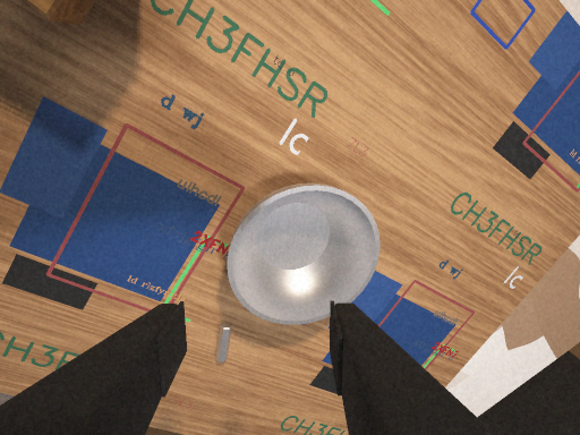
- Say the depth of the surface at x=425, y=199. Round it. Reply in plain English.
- The camera sees the surface at x=425, y=199 at a depth of 28 centimeters.
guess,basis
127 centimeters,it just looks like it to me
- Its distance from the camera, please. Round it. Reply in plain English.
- The distance between the lens and the surface at x=425, y=199 is 28 centimeters.
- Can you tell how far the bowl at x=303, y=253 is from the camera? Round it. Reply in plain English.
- The bowl at x=303, y=253 sits 27 centimeters from the camera.
